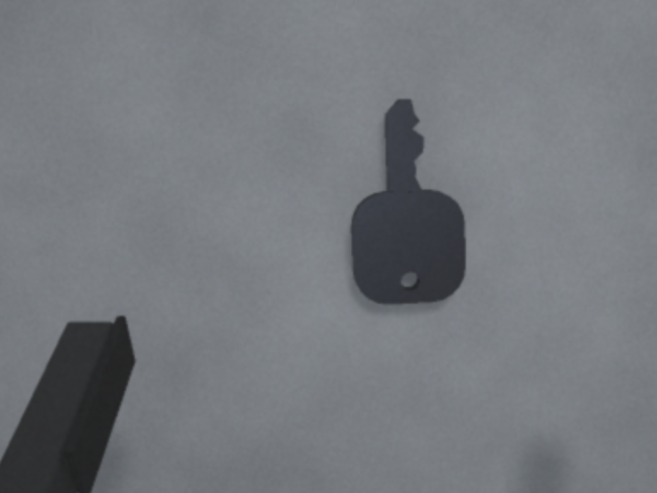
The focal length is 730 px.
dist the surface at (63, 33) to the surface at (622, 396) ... 145 millimeters
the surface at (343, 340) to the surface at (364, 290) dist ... 13 millimeters
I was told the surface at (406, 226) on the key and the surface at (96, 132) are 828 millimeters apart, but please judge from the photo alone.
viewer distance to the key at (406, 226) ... 154 millimeters
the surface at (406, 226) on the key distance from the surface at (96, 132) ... 67 millimeters
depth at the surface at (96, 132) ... 152 millimeters
